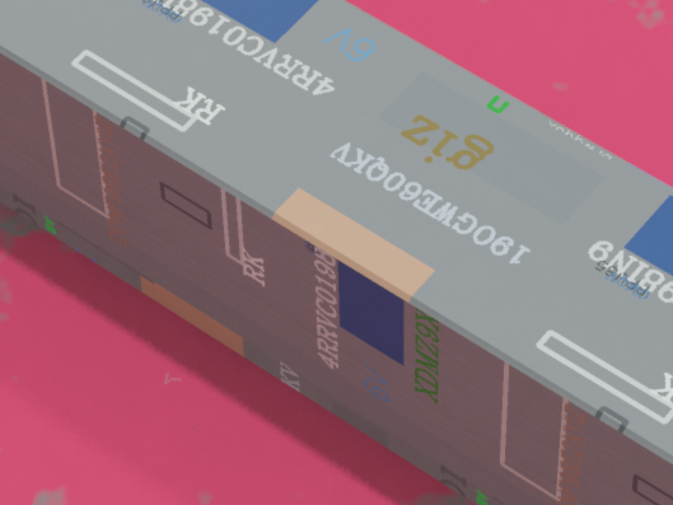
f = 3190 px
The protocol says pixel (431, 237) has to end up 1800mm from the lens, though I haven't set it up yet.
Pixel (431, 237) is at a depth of 498mm.
